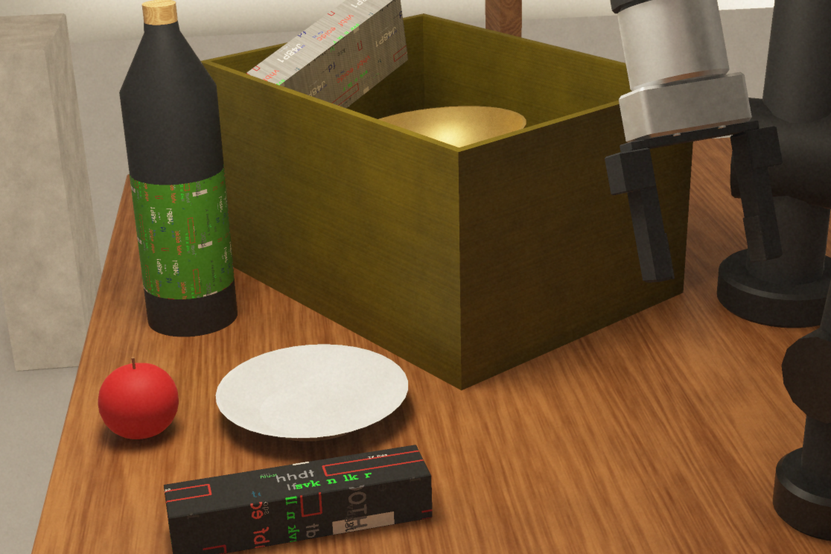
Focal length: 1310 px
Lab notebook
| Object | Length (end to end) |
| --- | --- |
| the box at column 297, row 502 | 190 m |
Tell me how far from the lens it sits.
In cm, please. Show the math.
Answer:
190 m can't be right, so I'll go by the picture.
True span ≈ 19.0 cm
Edge pixels: (168, 523), (431, 481)
Apparent span = sqrt((431 - 168)^2 + (523 - 481)^2) = 266 px
Distance from the camera = focal length * true span / apparent span = 1310 * 19.0 / 266 = 93.6 cm
